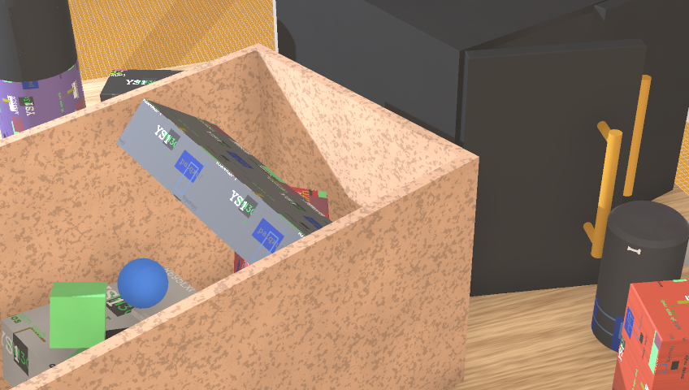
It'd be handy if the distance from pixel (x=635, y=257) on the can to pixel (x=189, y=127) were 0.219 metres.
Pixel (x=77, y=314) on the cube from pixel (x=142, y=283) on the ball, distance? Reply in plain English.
Between pixel (x=77, y=314) on the cube and pixel (x=142, y=283) on the ball, the distance is 0.07 metres.
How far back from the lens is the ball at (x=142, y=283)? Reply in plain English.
Measured from the camera, the ball at (x=142, y=283) is 0.815 metres away.
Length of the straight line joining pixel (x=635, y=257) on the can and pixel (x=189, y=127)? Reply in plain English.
Taking depth into account, pixel (x=635, y=257) on the can and pixel (x=189, y=127) are 0.37 metres apart.
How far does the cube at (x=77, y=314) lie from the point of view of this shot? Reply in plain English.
The camera sees the cube at (x=77, y=314) at a depth of 0.758 metres.
